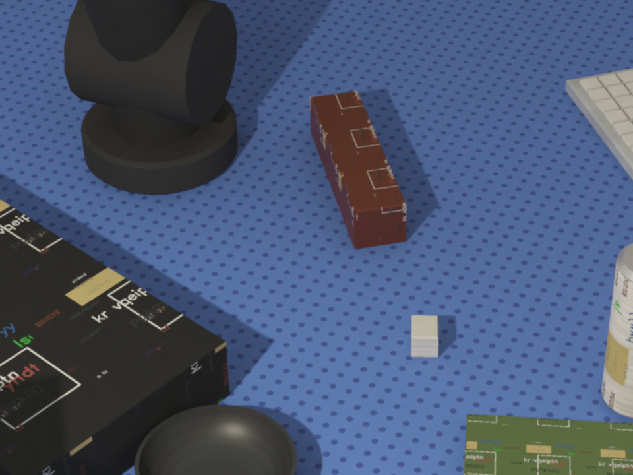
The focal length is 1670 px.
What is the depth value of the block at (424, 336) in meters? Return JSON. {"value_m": 1.28}
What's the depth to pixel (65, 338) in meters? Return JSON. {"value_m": 1.23}
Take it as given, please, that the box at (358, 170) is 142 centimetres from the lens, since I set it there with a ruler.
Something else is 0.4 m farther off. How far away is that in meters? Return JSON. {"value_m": 1.82}
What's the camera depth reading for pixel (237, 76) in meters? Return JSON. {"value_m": 1.61}
